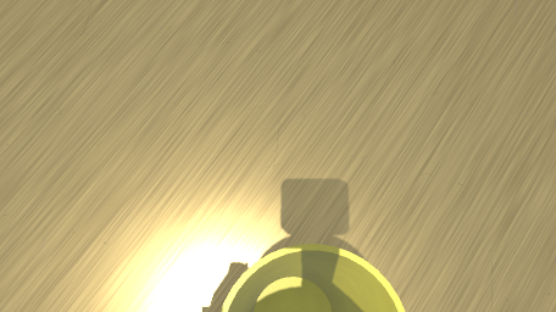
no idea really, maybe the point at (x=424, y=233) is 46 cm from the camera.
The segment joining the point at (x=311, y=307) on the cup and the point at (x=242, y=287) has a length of 11 cm.
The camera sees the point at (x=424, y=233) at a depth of 30 cm.
